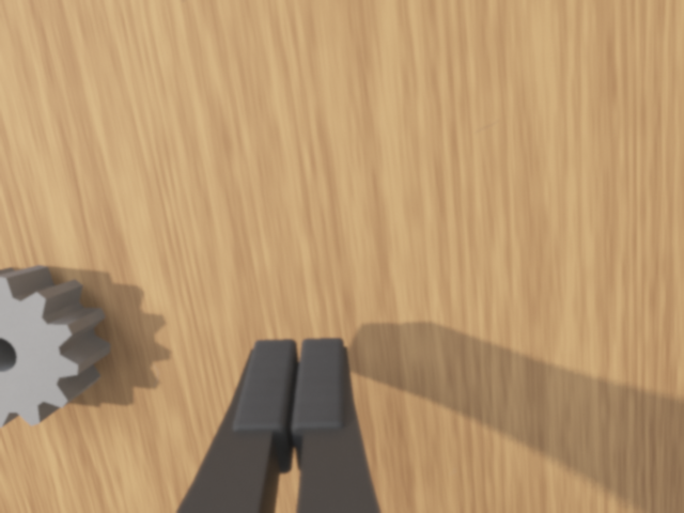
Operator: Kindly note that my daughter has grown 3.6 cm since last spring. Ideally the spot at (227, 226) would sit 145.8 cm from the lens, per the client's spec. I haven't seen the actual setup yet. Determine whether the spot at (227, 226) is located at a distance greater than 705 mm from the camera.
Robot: Nope.
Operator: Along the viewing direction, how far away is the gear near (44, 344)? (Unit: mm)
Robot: 87
